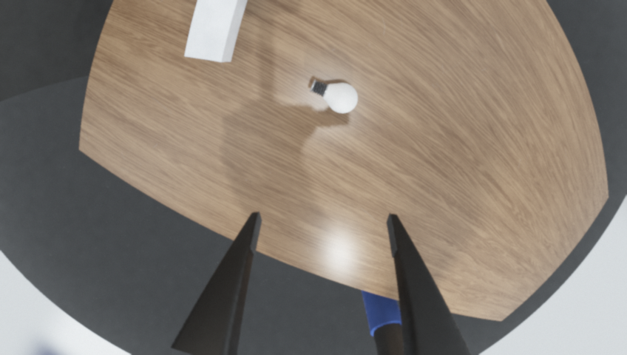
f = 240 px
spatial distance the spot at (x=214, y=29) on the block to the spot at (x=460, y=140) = 35.8 cm.
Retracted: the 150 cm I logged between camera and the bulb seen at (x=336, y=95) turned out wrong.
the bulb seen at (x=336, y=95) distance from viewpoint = 25.6 cm.
